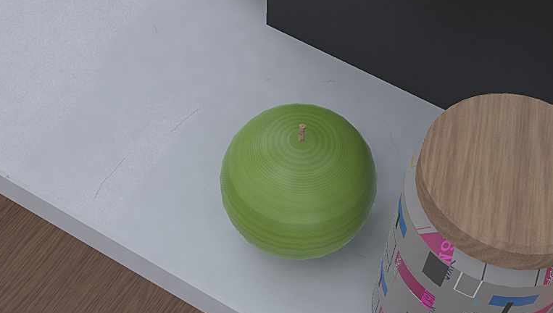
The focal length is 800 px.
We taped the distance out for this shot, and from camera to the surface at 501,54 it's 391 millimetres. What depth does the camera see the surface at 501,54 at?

391 millimetres

